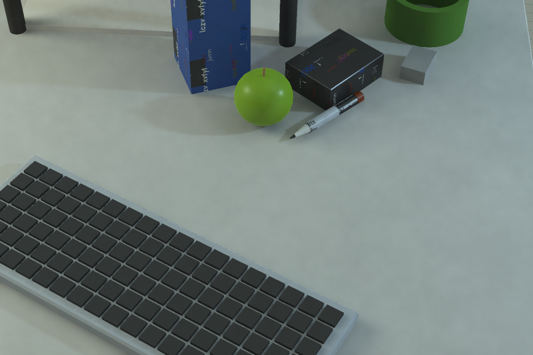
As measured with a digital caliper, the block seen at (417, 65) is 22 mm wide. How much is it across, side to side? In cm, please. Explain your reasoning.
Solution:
Physical size ≈ 2.2 cm, as given
So the width is 2.2 cm.
